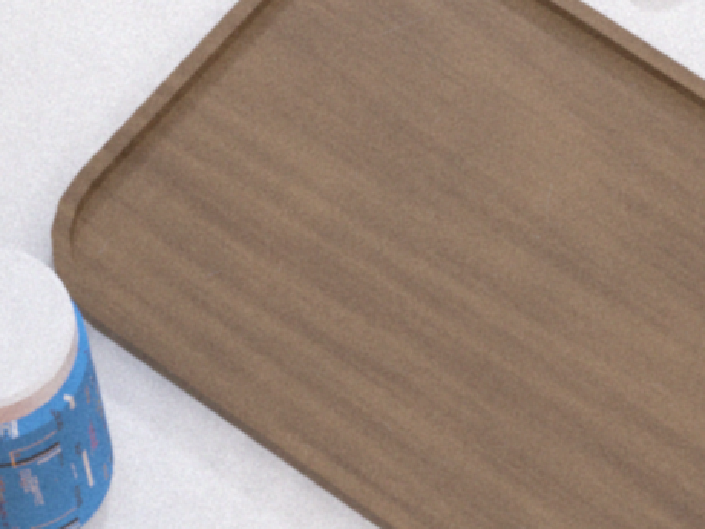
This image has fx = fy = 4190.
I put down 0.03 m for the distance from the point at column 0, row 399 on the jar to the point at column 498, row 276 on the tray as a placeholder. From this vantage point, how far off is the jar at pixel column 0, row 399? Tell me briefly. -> Close to 1.34 m.
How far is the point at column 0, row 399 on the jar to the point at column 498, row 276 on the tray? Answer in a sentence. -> My estimate is 0.22 m.
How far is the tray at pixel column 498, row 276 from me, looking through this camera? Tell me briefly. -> 1.48 m, roughly.
